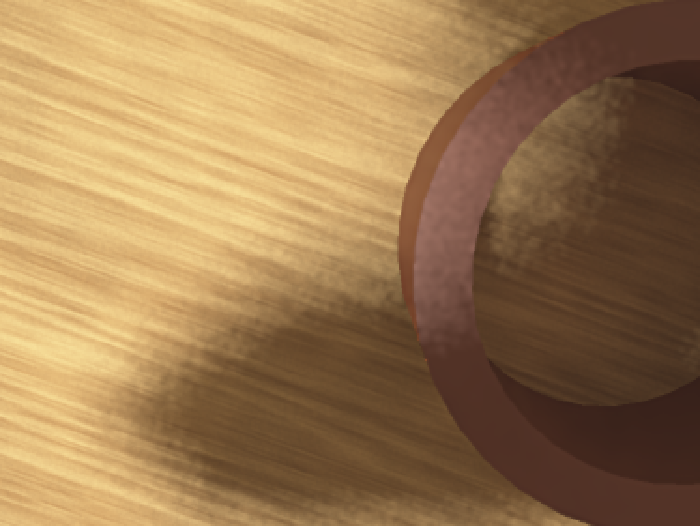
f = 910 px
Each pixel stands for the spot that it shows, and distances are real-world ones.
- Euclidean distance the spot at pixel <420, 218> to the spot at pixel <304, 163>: 5 cm
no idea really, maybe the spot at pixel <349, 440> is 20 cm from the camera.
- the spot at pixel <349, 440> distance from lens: 21 cm
